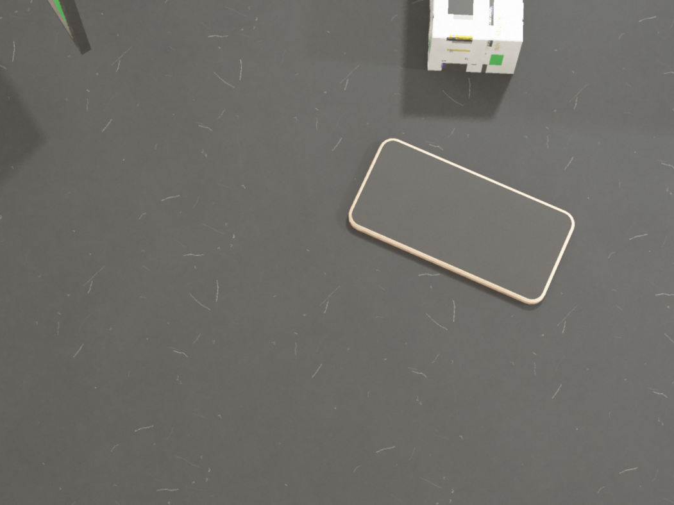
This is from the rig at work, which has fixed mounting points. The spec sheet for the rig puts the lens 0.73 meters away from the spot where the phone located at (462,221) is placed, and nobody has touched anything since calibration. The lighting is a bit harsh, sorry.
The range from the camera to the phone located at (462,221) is 0.73 meters.
